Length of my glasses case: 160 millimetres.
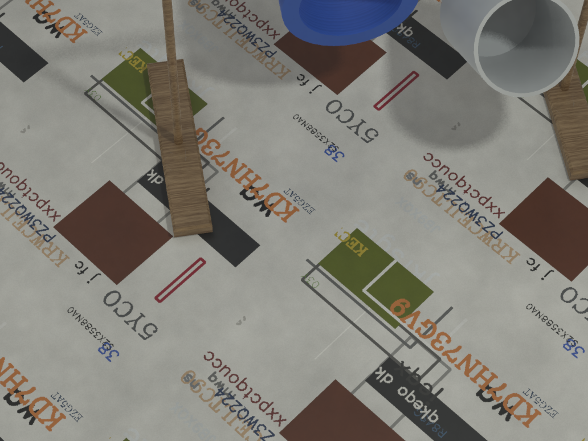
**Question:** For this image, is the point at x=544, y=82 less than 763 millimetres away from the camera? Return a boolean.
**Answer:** false

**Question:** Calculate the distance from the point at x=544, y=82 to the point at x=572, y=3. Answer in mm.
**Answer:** Somewhere around 228 millimetres.

